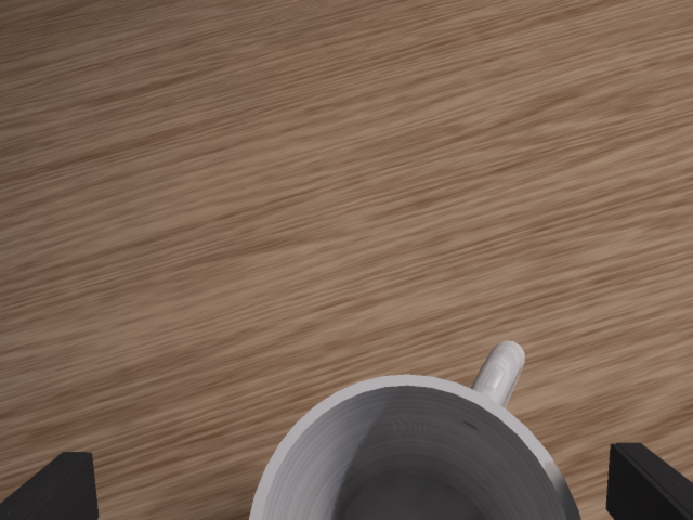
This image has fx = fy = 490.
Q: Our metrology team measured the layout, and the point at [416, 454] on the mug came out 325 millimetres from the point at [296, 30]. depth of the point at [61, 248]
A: Relative to the camera, the point at [61, 248] sits at a depth of 266 millimetres.
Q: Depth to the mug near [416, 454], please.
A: Along the camera's viewing axis, the mug near [416, 454] is 151 millimetres out.
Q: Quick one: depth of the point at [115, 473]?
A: In camera coordinates, the point at [115, 473] has a depth of 191 millimetres.
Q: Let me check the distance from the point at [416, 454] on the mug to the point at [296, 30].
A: Taking depth into account, the point at [416, 454] on the mug and the point at [296, 30] are 325 millimetres apart.
